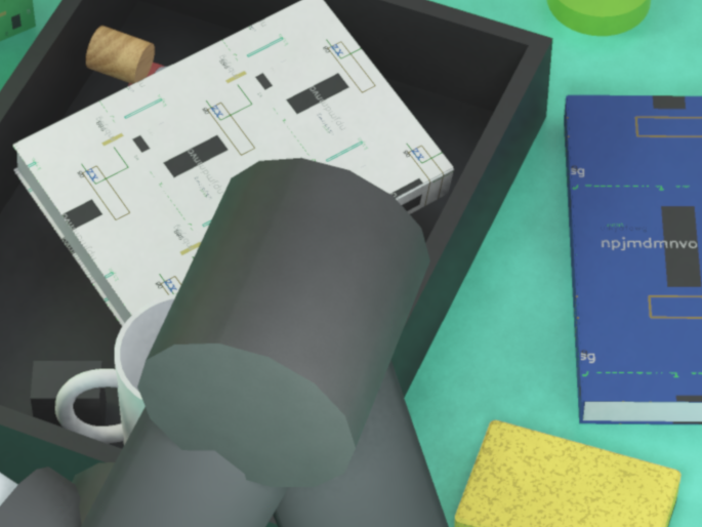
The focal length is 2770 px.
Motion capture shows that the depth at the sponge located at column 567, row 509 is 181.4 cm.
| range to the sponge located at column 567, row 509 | 181.4 cm. |
